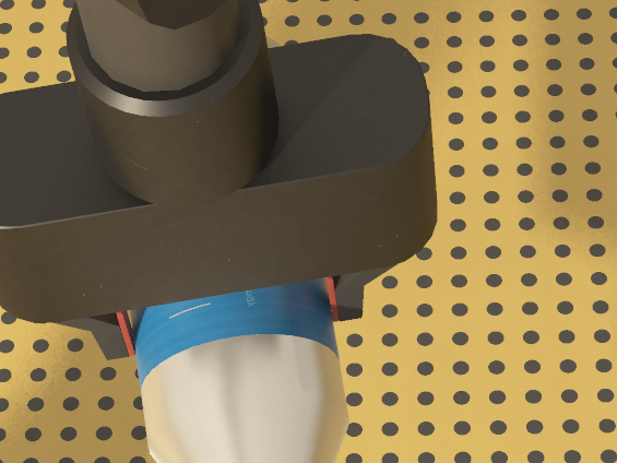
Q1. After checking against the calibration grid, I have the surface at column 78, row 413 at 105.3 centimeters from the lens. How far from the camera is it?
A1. Using the given value, 105.3 centimeters.

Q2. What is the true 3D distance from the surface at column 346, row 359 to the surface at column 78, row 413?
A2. I get 10.3 centimeters.

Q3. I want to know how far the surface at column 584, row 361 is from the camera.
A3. 105.5 centimeters.

